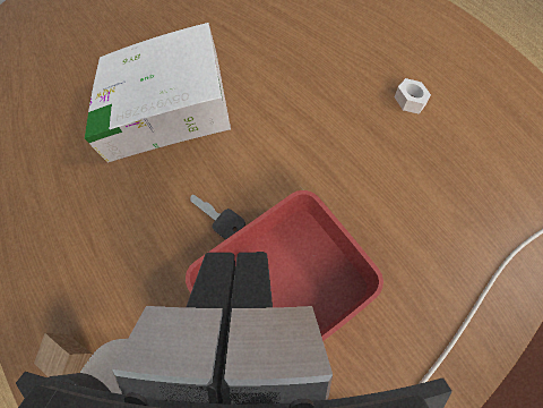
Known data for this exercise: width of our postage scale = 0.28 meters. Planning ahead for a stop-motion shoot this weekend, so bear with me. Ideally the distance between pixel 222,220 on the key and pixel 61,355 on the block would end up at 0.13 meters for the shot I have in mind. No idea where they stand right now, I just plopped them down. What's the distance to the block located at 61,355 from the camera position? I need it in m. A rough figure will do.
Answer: 0.18 meters
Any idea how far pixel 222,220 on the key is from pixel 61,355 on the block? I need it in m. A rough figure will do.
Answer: 0.18 meters
